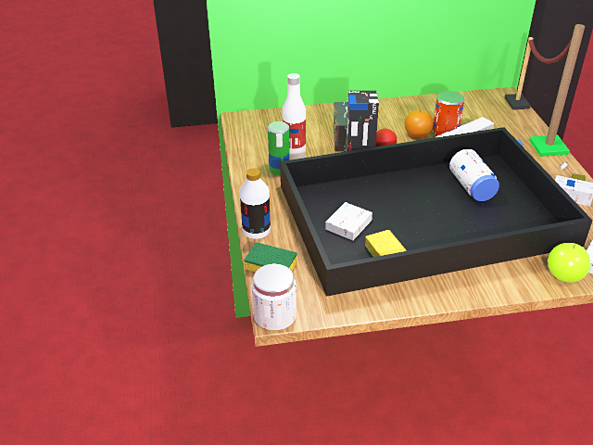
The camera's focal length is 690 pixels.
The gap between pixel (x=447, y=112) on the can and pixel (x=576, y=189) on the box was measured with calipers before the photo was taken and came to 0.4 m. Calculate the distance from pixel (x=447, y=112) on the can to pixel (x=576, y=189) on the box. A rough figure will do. 0.4 m
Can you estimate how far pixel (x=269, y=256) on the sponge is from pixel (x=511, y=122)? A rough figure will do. 0.9 m
